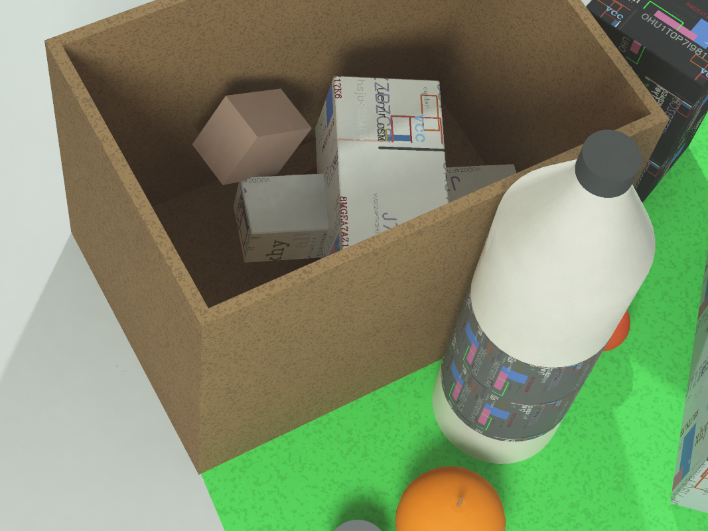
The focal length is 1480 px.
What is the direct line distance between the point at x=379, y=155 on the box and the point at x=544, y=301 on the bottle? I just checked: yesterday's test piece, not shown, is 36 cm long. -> 19 cm.
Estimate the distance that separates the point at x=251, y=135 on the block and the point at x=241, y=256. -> 14 cm.
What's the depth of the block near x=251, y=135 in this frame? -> 91 cm.
